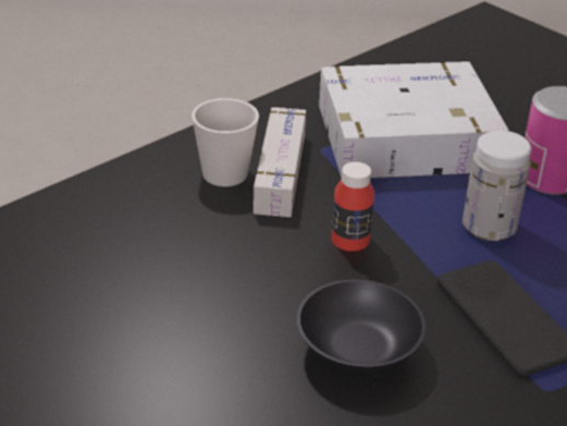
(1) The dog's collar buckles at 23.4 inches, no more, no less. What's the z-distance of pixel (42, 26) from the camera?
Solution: 135.1 inches
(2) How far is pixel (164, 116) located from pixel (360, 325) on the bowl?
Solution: 80.1 inches
